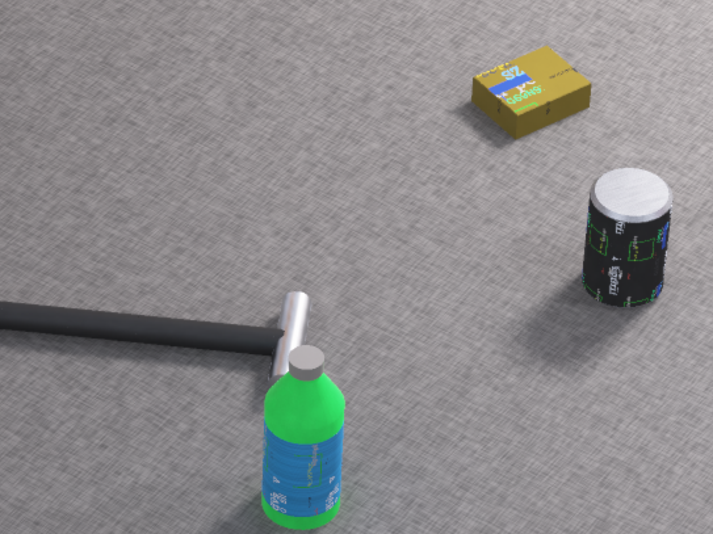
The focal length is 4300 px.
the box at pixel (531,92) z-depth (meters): 4.05
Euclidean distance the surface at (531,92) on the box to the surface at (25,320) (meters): 0.56
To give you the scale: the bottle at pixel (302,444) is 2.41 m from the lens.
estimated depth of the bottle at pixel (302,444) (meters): 2.41
